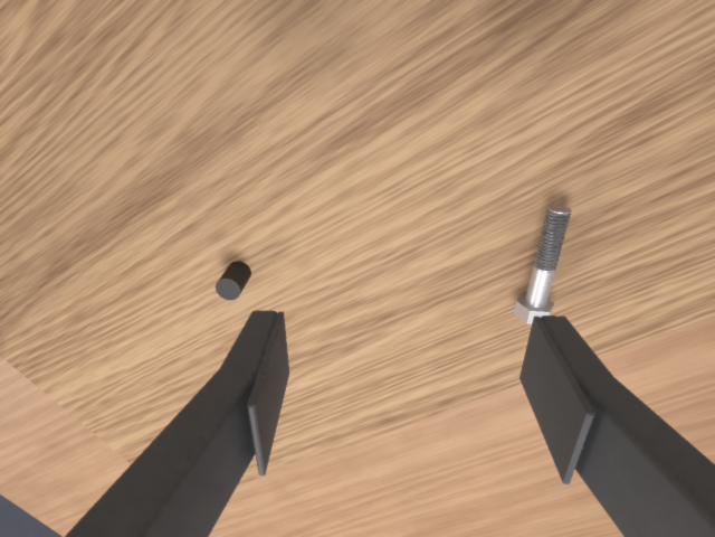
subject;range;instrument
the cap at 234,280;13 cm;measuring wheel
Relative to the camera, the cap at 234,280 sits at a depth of 13 cm.
